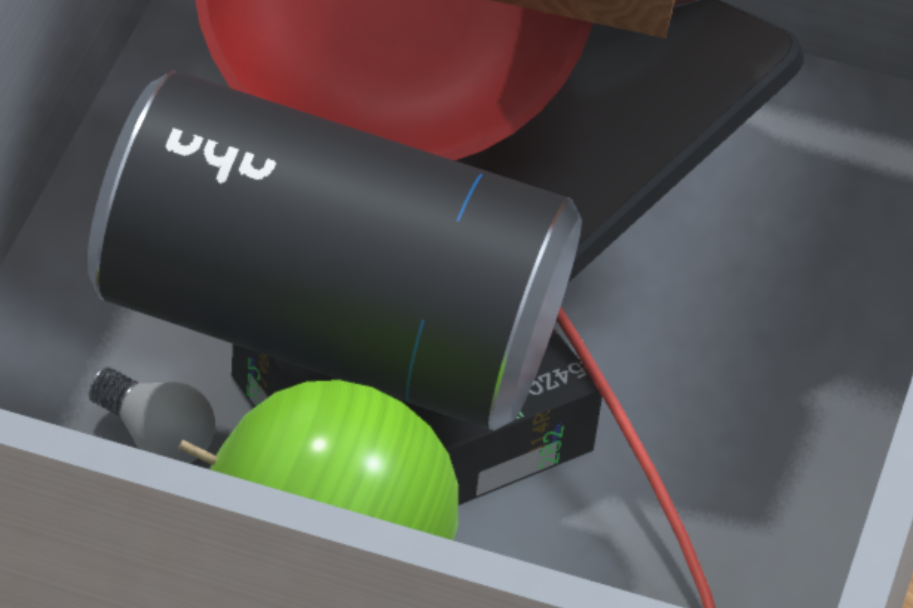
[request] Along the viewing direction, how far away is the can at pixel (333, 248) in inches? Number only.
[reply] 37.9
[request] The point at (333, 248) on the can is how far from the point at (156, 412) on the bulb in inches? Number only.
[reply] 4.3
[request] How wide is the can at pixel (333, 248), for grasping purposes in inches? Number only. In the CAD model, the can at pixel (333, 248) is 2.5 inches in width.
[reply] 2.5
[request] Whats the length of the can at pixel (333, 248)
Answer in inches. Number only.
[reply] 4.9
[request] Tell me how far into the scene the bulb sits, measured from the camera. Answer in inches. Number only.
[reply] 40.8
